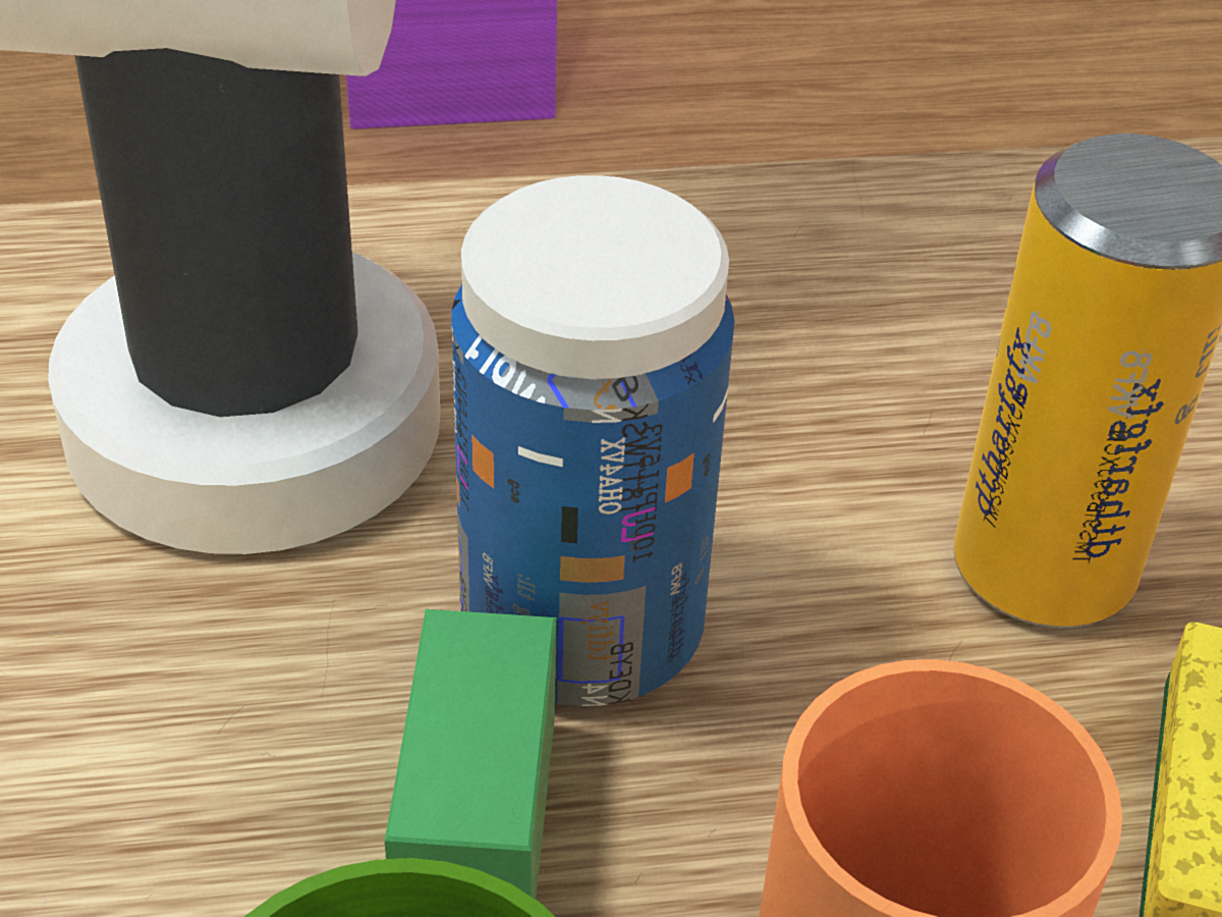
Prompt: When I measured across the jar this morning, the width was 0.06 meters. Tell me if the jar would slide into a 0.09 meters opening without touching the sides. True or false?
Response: True

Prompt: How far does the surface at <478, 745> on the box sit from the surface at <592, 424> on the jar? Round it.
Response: From the surface at <592, 424> on the jar to the surface at <478, 745> on the box it is 0.07 meters.

